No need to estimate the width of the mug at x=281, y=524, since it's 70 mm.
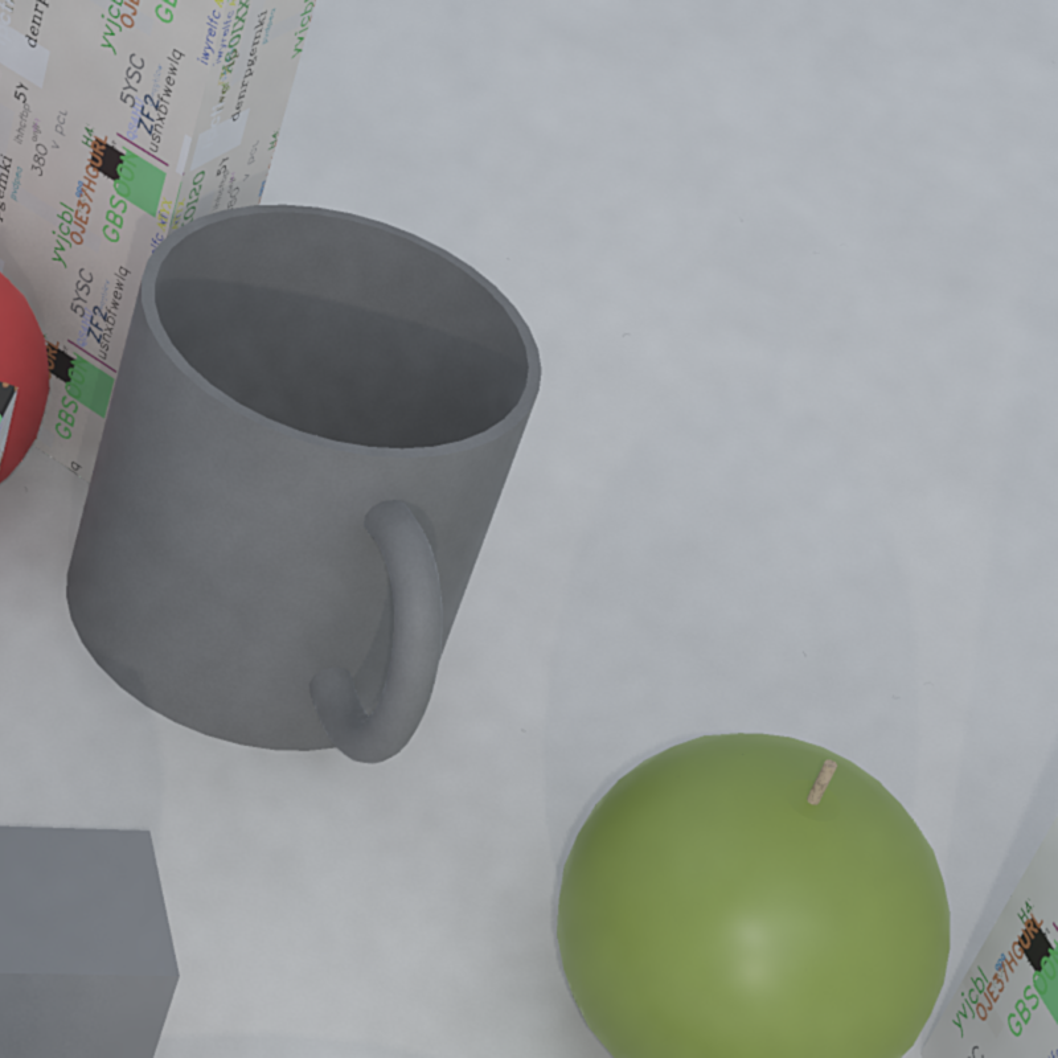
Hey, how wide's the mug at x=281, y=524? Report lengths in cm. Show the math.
True span = 7.0 cm (as stated)
There's nothing to calculate: the width is 7.0 cm.
